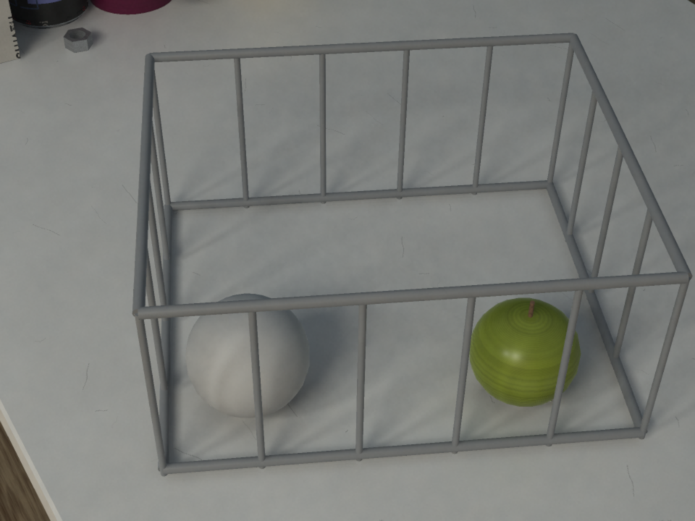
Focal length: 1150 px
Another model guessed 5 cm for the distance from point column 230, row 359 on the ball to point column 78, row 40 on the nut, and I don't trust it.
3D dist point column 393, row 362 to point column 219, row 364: 12 cm
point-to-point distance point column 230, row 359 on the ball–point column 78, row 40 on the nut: 41 cm
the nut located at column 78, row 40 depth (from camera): 90 cm
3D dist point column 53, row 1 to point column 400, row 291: 51 cm
